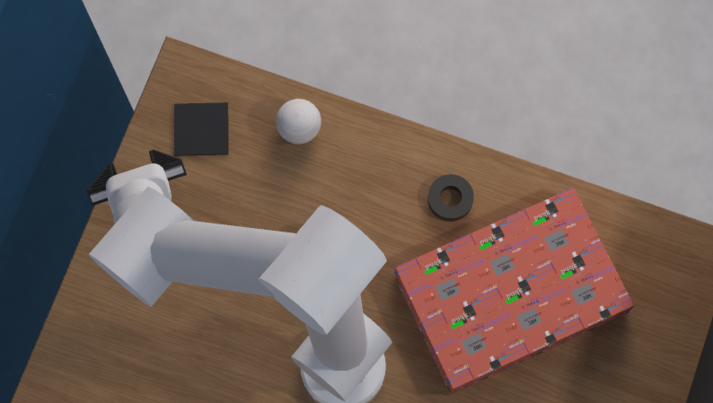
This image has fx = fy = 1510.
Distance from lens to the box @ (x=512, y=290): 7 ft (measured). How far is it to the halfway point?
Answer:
3.5 ft
